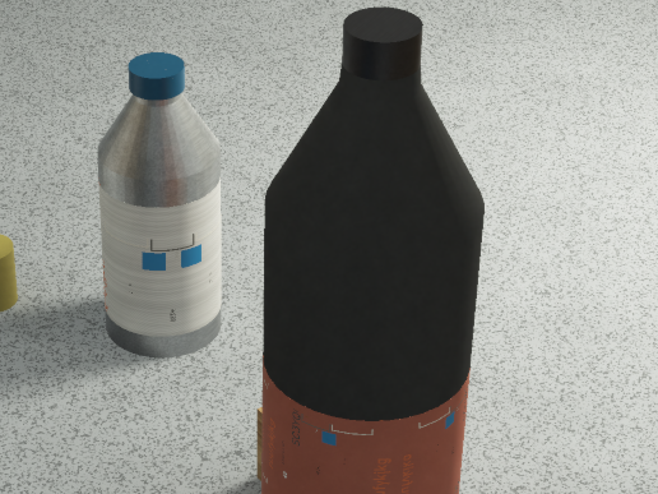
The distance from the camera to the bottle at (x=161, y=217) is 39.2 in.
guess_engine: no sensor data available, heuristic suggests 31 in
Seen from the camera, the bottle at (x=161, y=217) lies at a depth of 39.2 in.
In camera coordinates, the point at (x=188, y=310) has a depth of 40.7 in.
